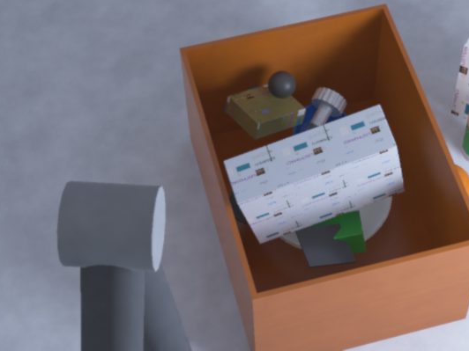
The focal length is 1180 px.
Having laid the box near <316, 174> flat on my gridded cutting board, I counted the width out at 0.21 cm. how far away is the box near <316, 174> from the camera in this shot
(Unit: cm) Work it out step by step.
0.21 cm can't be right, so I'll go by the picture.
True span ≈ 20.8 cm
Edges: (237, 204), (395, 146)
Apparent span = √((395 − 237)² + (204 − 146)²) = 168 px
Depth = focal length × true span ÷ apparent span = 1180 × 20.8 ÷ 168 = 146.1 cm
